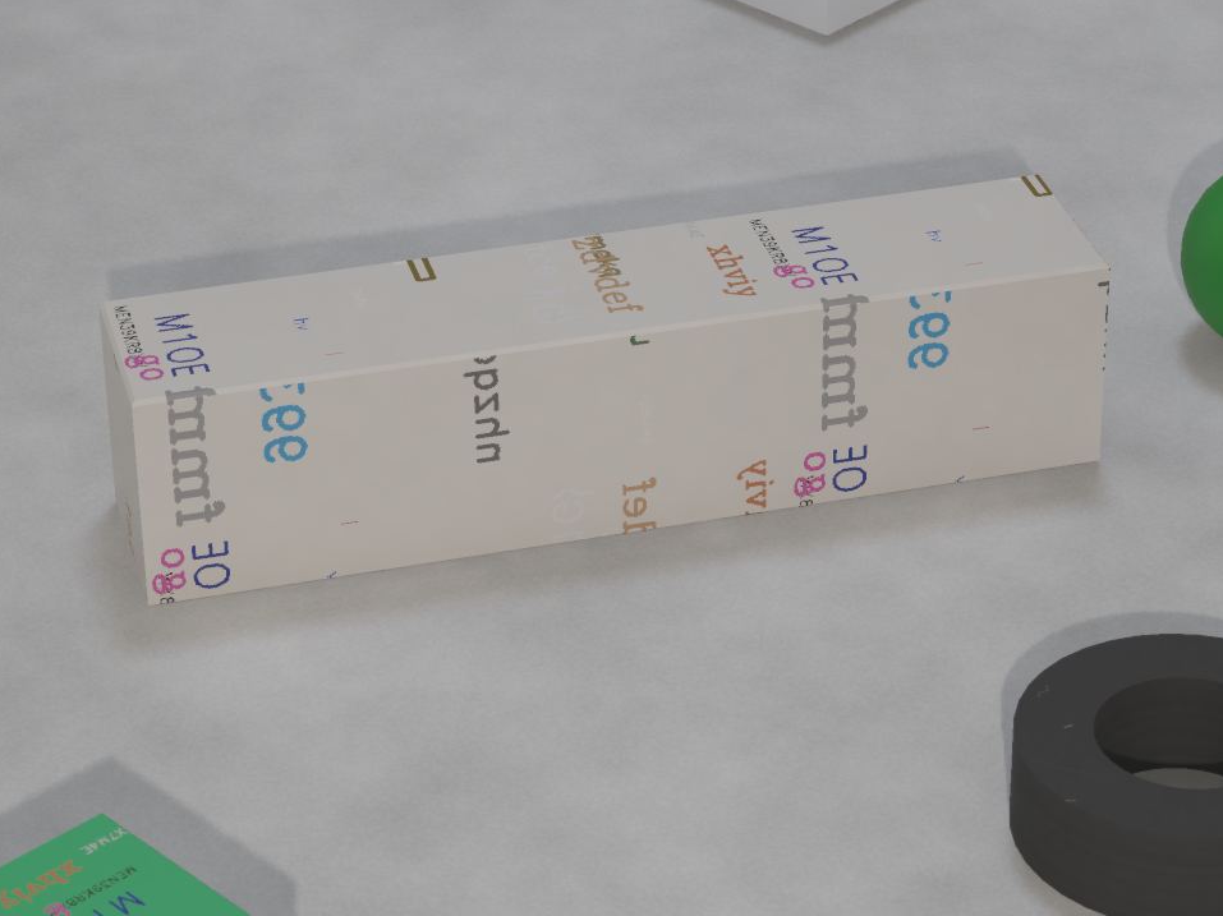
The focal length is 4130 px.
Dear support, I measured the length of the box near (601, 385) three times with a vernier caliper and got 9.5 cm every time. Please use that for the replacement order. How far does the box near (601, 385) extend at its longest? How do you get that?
Physical size ≈ 9.5 cm (from the question)
No estimate is needed, so the answer is 9.5 cm.
